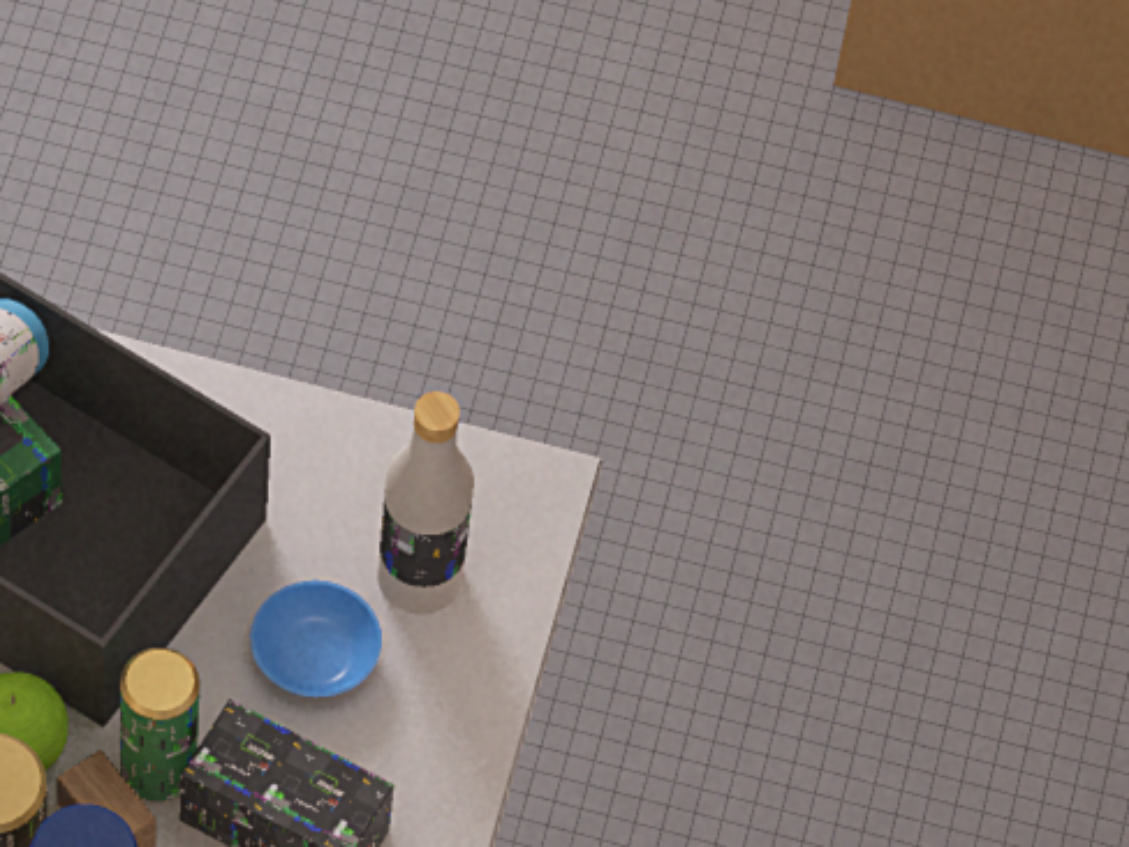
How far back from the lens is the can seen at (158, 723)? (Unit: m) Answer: 3.49 meters
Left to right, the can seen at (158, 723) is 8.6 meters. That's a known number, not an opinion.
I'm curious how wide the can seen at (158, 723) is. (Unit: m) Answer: It looks closer to 0.05 meters, so I'd double-check that 8.6 meters.
